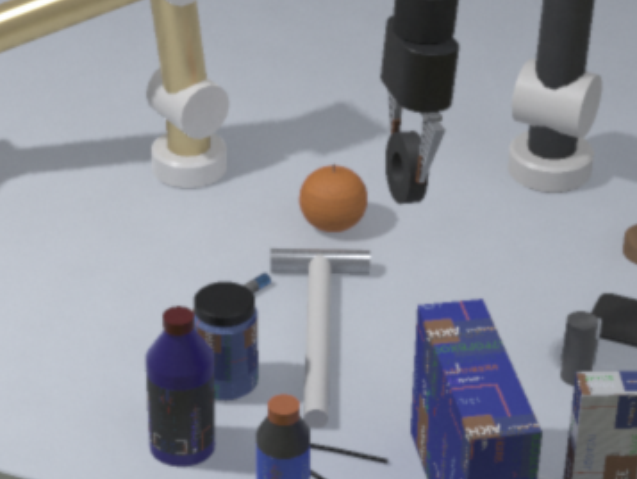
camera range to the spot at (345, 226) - 2.2 m
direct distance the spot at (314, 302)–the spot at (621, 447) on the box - 0.4 m
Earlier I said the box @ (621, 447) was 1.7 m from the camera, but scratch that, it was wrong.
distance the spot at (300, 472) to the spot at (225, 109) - 0.6 m
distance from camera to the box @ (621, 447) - 1.8 m
